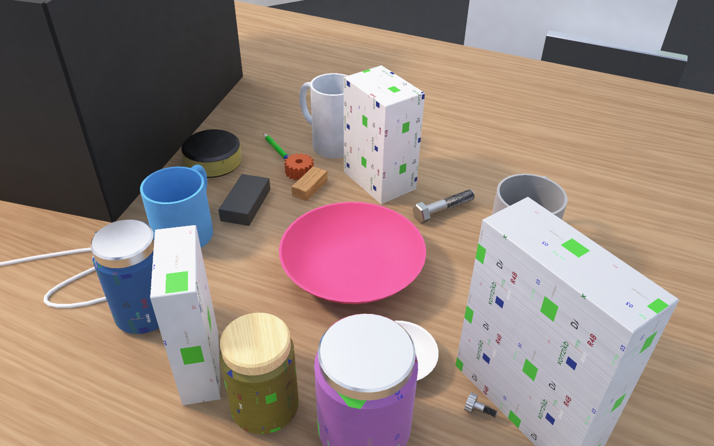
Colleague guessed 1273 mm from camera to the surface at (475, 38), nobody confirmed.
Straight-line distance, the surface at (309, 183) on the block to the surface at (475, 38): 2039 mm.
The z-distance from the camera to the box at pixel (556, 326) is 501 mm.
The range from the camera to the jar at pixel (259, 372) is 534 mm.
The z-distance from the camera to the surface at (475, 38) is 2683 mm.
